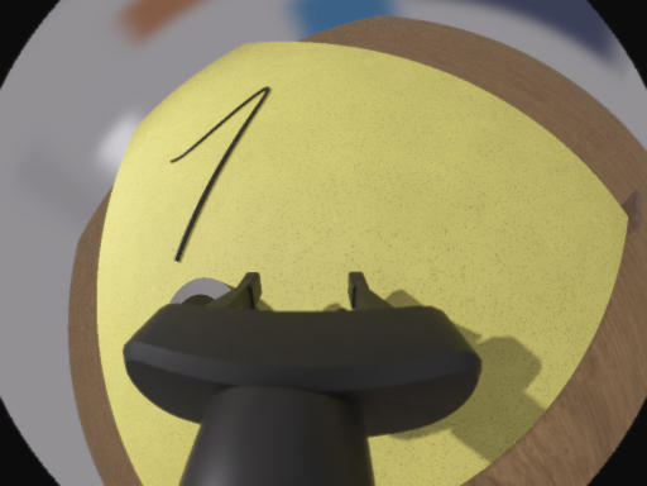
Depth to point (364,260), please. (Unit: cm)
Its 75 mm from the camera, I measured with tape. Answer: 7.5 centimeters
